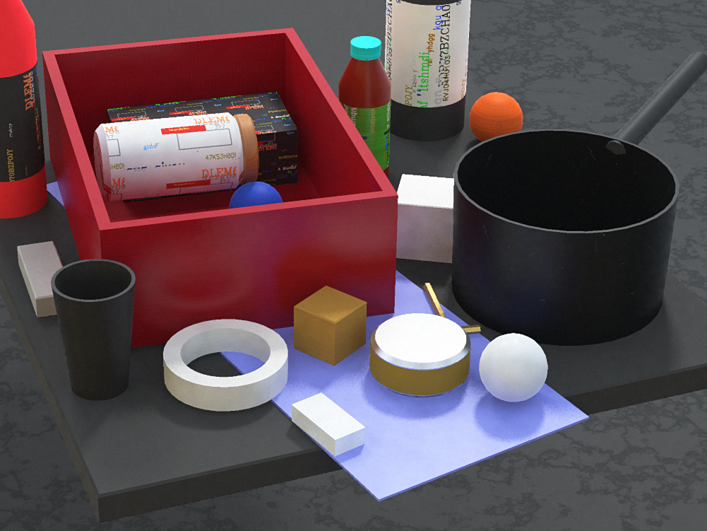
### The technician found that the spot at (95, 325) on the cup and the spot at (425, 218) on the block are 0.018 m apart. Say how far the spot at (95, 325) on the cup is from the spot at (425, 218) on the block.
0.018 m can't be right. It looks like about 0.37 m.

